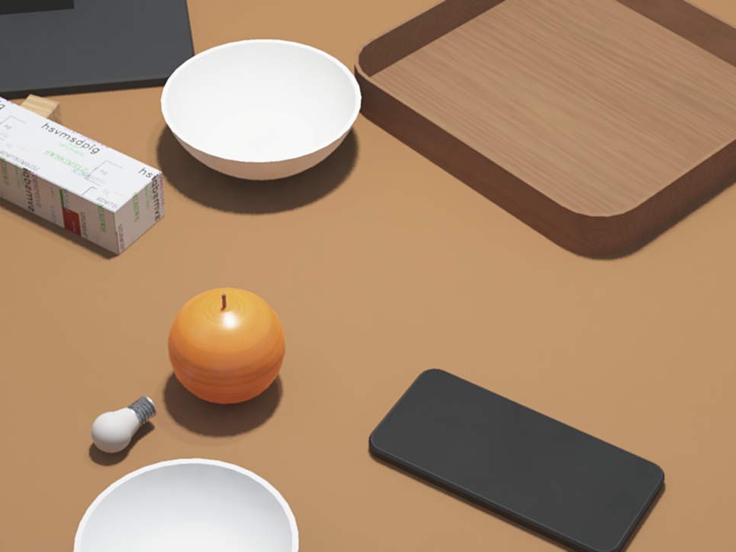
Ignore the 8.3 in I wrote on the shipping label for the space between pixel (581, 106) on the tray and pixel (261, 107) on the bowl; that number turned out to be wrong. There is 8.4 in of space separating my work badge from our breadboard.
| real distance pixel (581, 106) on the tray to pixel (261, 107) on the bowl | 8.8 in. |
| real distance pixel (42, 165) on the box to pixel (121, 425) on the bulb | 8.7 in. |
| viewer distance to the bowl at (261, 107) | 51.1 in. |
